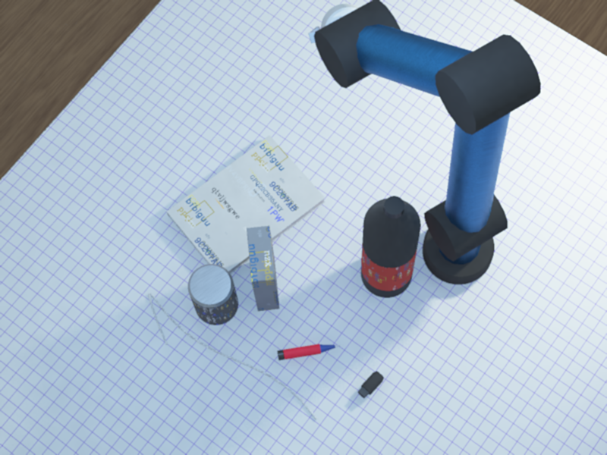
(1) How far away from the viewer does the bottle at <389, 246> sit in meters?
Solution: about 1.81 m
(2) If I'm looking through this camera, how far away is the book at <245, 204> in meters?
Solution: about 2.08 m
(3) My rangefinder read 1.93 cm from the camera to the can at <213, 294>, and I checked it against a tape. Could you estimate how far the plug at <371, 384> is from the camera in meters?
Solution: about 1.96 m
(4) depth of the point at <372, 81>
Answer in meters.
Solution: about 2.18 m
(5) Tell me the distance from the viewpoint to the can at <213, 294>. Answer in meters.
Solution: 1.93 cm can't be right. It looks like about 1.93 m.
